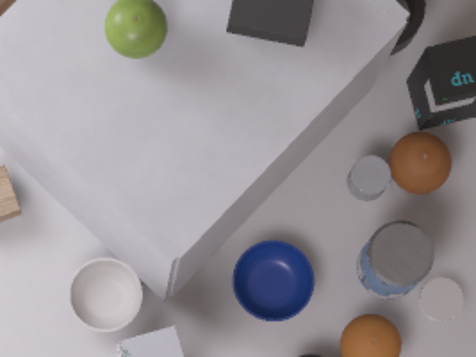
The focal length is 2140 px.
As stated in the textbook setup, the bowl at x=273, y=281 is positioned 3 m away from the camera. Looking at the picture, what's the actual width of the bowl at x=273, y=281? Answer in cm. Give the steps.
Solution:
Depth = 300.0 cm (as stated)
Edge pixels: (232, 281), (312, 281)
Size in pixels = 312 - 232 = 80 px
Actual size = depth × size in pixels / focal length = 300.0 × 80 / 2140 = 11.2 cm
